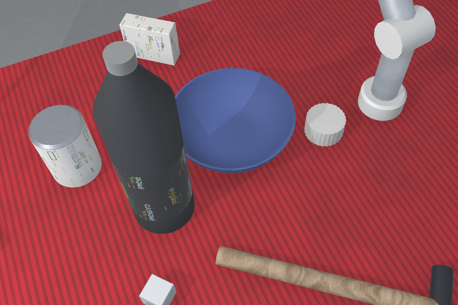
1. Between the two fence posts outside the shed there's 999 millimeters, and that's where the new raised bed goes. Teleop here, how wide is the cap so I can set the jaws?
Roughly 58 millimeters.
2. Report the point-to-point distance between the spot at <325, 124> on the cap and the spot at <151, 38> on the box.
roughly 316 millimeters
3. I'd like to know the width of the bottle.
About 84 millimeters.
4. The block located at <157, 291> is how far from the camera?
Approximately 641 millimeters.
